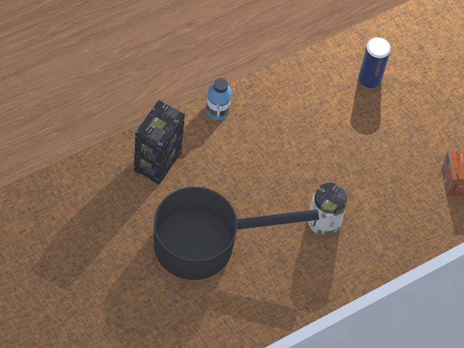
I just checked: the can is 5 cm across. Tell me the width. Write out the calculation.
Real span: about 5.0 cm (as stated)
So the width is 5.0 cm.
